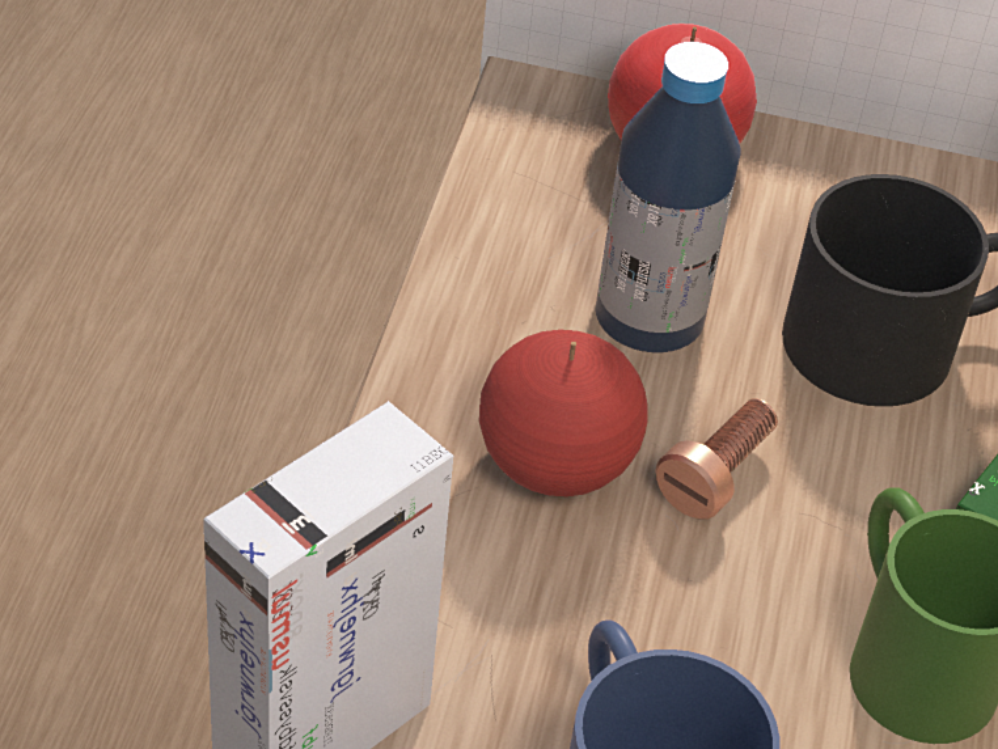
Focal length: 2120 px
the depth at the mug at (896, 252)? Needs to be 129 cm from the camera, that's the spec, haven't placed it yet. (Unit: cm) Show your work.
True size ≈ 9.3 cm
Opposite edges: (805, 241), (960, 337)
Apparent size = √((960 − 805)² + (337 − 241)²) = 182 px
Distance from the camera = focal length × true size ÷ apparent size = 2120 × 9.3 ÷ 182 = 108.3 cm
